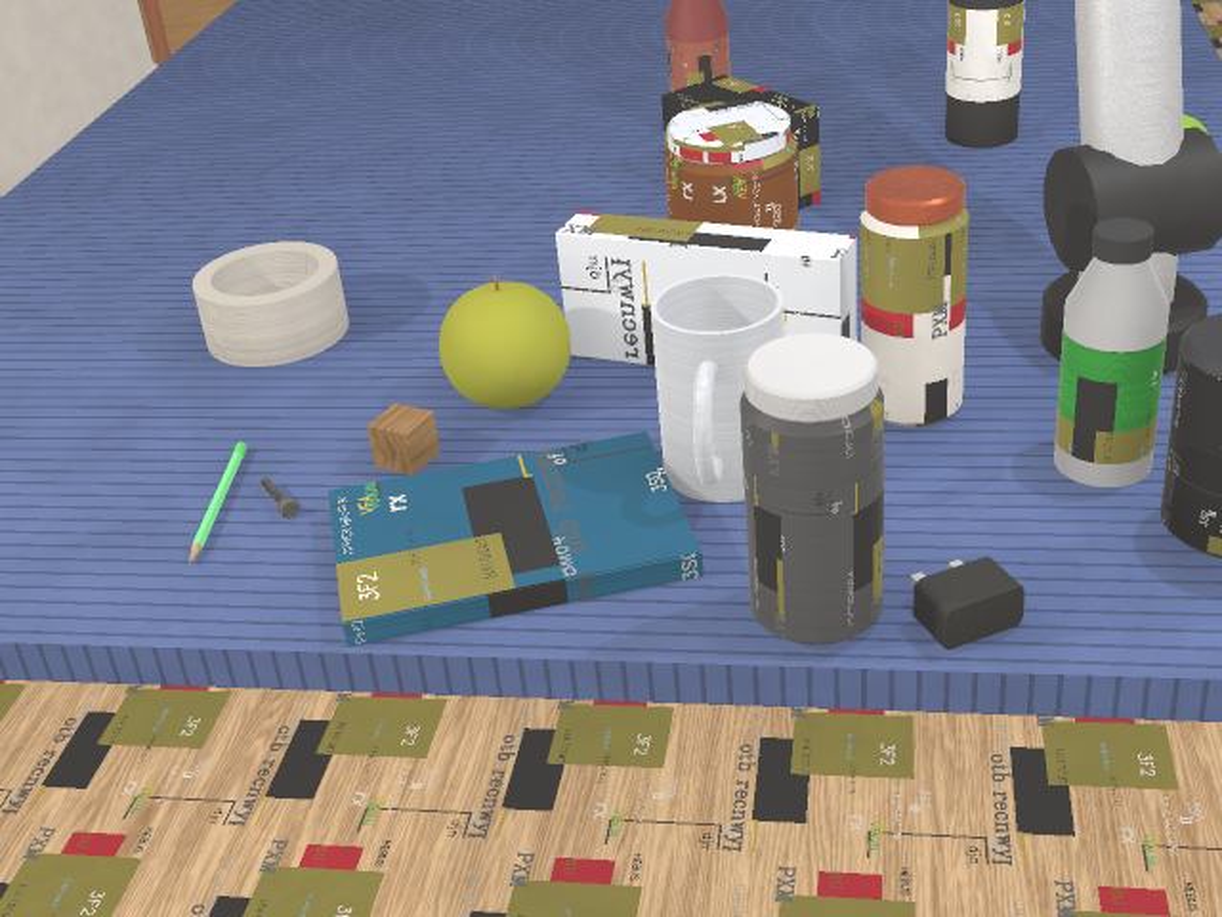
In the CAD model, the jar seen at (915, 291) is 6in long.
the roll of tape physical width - 3.9in
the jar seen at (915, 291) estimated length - 6in
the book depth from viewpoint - 33.7in
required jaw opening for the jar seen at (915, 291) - 2.3in
